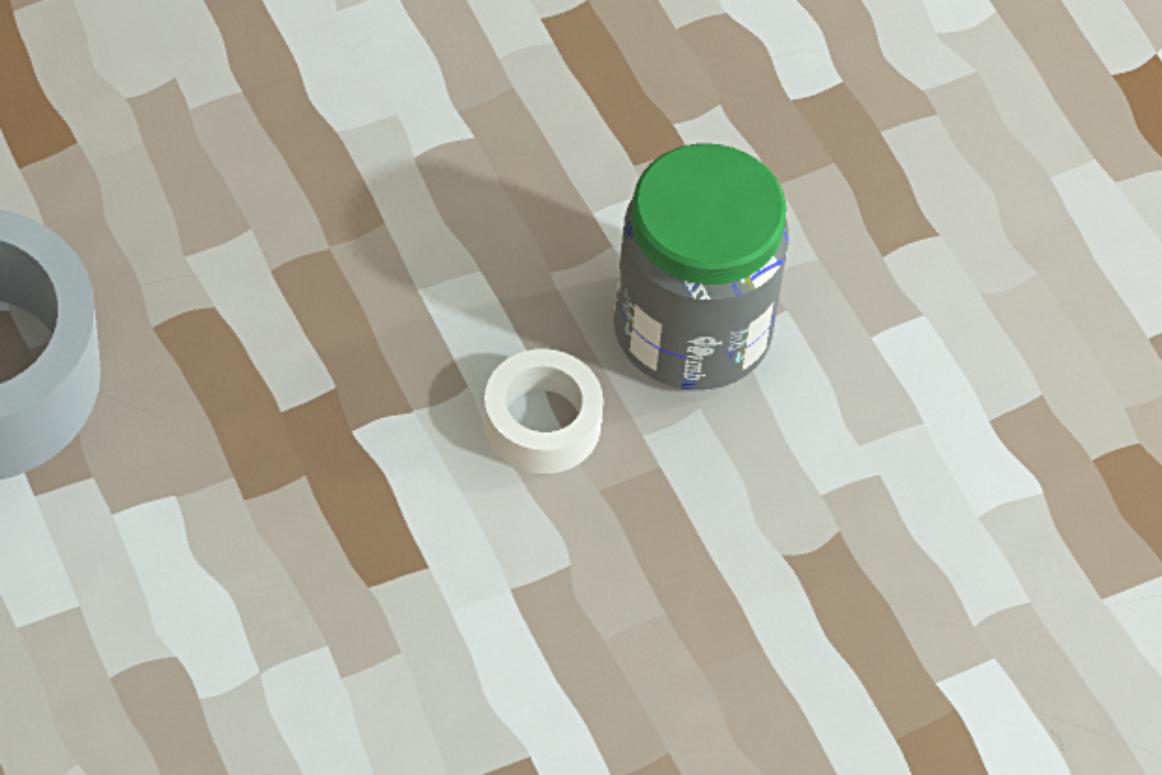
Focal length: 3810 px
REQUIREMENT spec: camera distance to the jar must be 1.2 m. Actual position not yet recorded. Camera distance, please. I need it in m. Roughly 1.52 m from the viewpoint.
